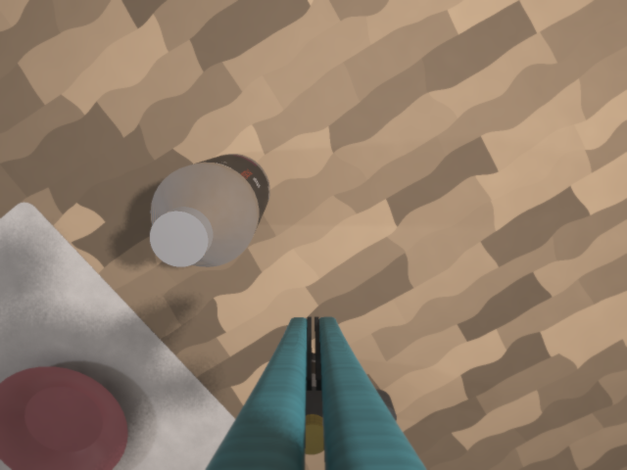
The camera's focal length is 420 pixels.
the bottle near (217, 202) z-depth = 25cm
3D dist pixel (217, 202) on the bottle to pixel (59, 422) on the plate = 37cm
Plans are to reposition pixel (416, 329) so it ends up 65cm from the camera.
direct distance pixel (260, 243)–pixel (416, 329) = 19cm
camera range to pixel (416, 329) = 45cm
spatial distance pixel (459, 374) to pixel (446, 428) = 7cm
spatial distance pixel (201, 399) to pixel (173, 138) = 28cm
